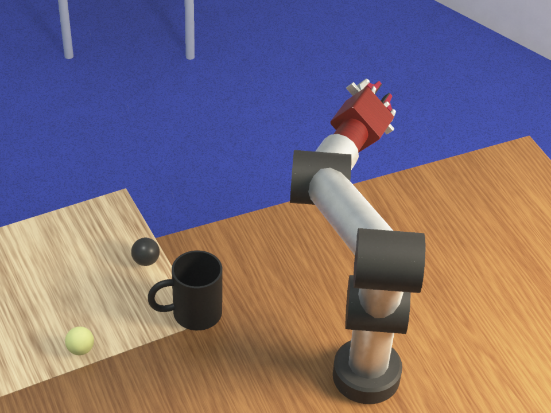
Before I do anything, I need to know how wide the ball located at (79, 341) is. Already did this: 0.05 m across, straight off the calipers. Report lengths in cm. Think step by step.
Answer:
Actual size = 5.0 cm, as given
No estimate is needed, so the answer is 5.0 cm.
